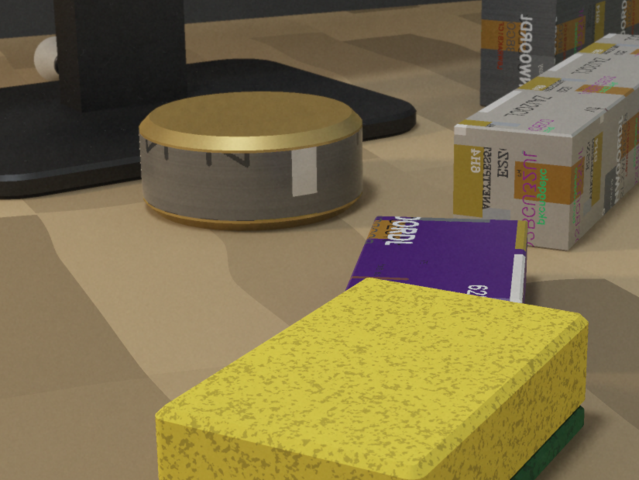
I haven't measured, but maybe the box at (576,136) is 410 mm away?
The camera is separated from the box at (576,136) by 490 mm.
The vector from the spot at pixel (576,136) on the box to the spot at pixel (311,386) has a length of 206 mm.
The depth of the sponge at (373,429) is 295 mm.
